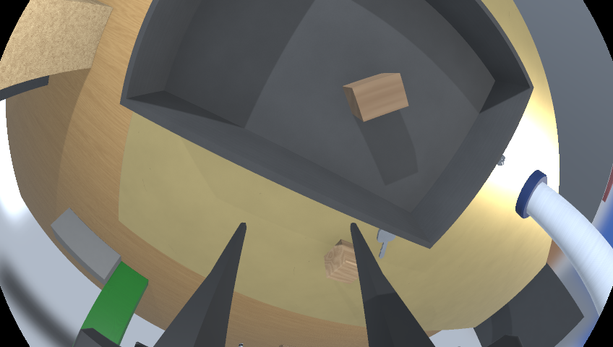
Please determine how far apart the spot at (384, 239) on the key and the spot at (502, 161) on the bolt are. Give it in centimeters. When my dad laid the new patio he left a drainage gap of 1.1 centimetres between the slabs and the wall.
17.7 centimetres
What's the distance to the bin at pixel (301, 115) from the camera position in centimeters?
15.1 centimetres
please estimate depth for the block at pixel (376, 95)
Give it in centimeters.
11.5 centimetres
